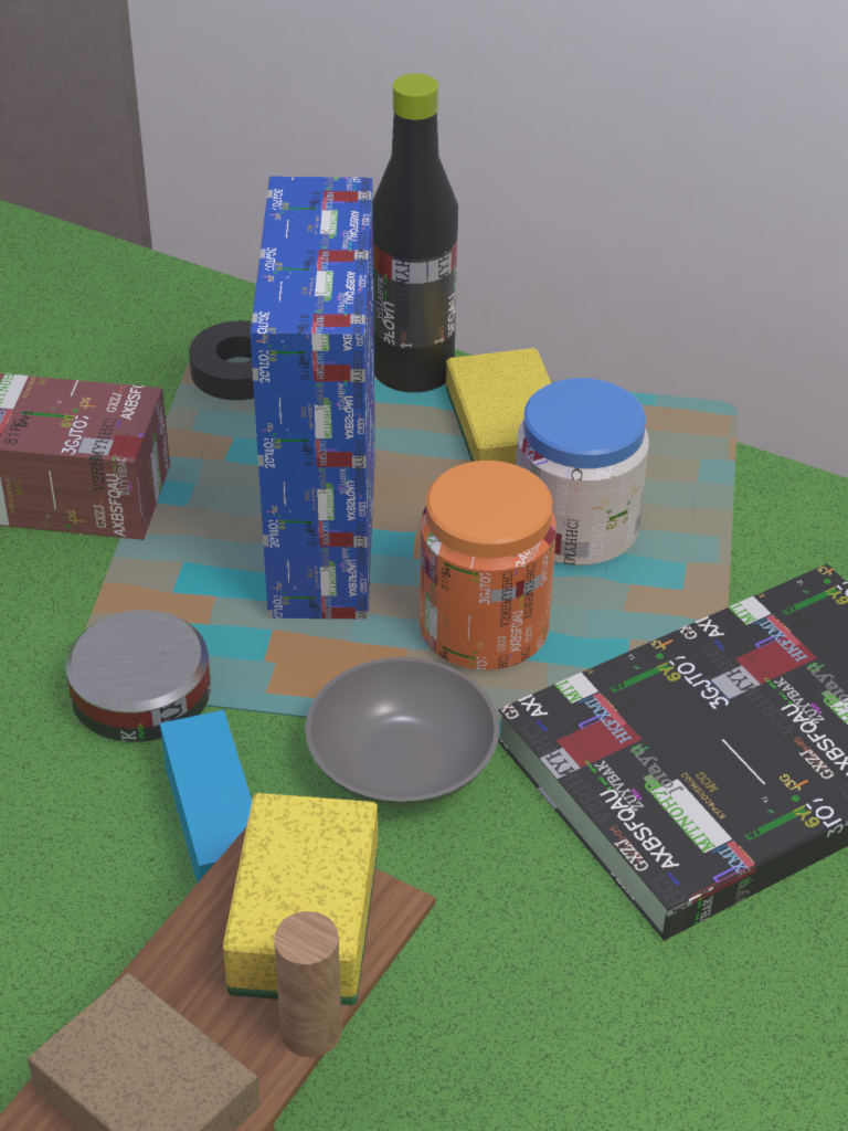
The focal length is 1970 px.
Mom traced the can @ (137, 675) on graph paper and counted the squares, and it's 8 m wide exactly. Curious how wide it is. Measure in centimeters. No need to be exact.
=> About 8 cm, going by the photo. Is 8 m a typo?
